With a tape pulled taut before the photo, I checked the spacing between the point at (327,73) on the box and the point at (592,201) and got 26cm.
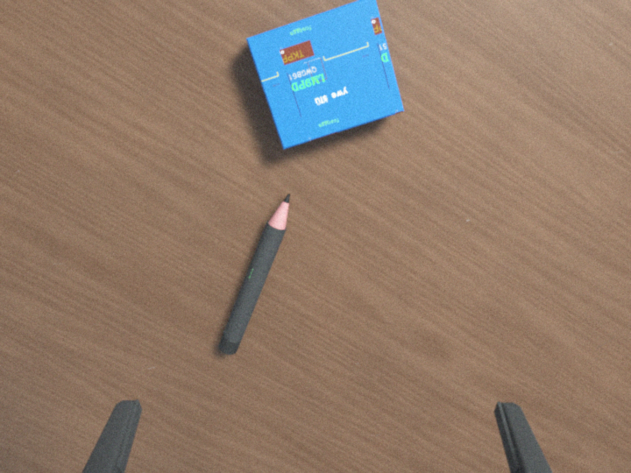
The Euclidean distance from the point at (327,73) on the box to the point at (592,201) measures 26cm.
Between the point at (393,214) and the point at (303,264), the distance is 9.3cm.
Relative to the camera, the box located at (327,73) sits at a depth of 41.6cm.
